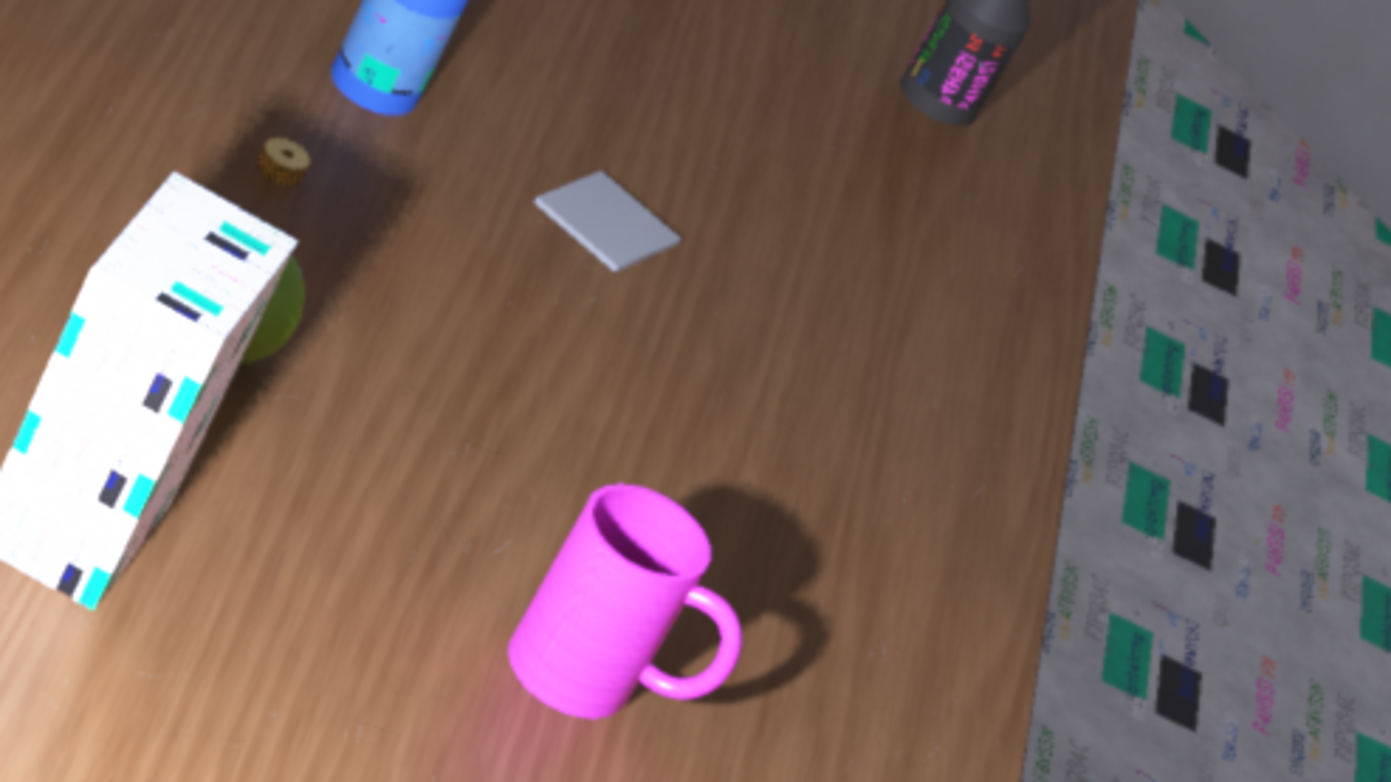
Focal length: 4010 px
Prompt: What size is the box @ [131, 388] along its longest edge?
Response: 0.2 m

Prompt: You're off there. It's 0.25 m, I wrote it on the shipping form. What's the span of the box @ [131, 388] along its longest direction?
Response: 0.25 m

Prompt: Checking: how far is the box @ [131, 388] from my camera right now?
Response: 2.31 m

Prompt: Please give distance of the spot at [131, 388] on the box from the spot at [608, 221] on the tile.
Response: 0.71 m

